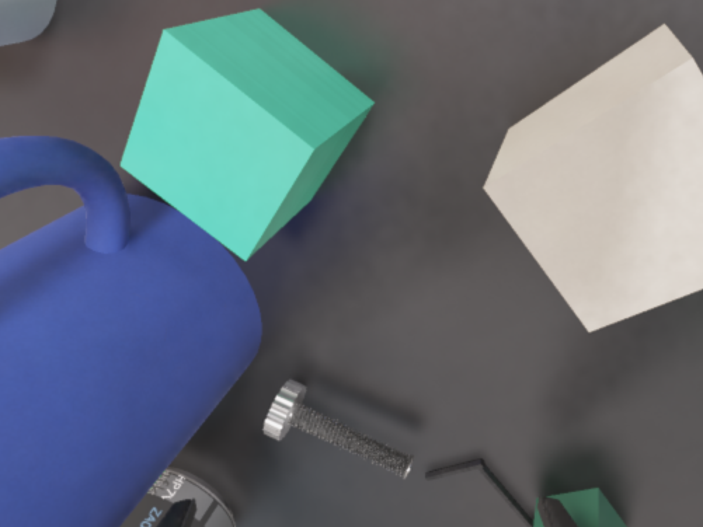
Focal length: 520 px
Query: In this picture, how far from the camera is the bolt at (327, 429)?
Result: 16.8 cm
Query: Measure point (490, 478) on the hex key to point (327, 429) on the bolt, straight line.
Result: 5.5 cm
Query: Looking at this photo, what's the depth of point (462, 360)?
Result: 14.8 cm
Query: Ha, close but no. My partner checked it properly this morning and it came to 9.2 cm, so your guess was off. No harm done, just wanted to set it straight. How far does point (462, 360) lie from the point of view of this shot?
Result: 9.2 cm
